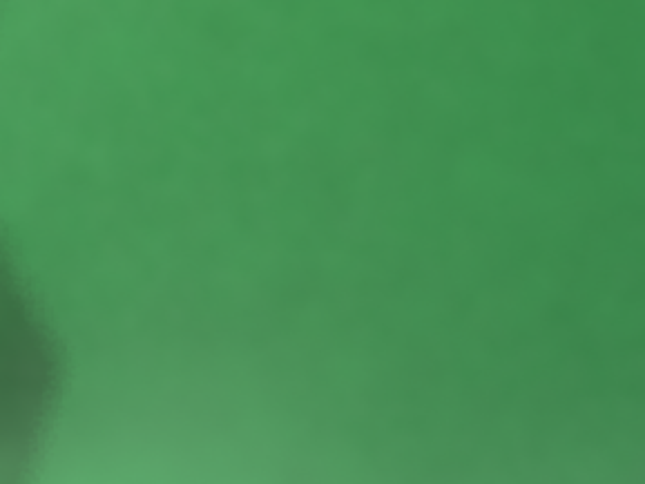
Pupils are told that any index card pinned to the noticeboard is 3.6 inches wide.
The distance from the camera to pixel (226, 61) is 7.3 inches.
